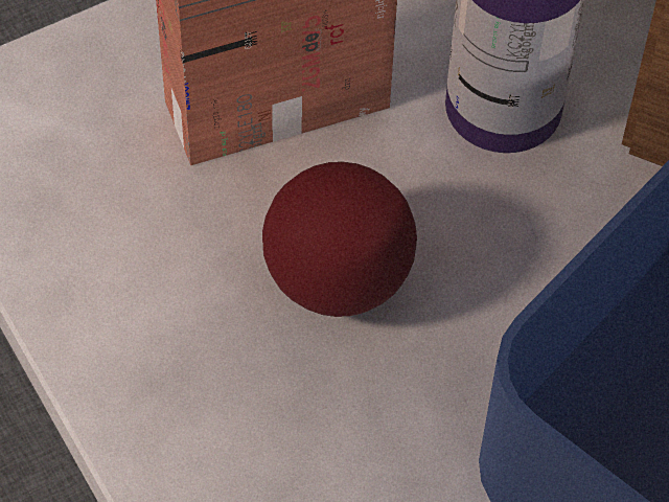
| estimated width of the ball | 7 cm |
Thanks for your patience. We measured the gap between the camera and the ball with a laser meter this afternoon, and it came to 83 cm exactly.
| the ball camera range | 83 cm |
